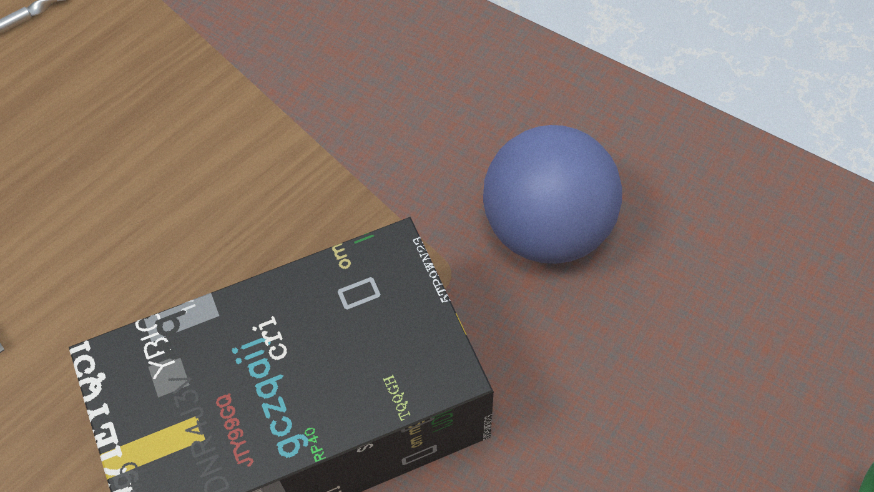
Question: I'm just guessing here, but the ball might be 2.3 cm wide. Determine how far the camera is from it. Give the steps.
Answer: True span ≈ 6.5 cm
Endpoints: (483, 194), (622, 194)
Span in the image = 622 − 483 = 139 px
Focal length ≈ 1110 px
Depth = focal length × true span ÷ span in the image = 1110 × 6.5 ÷ 139 = 51.9 cm
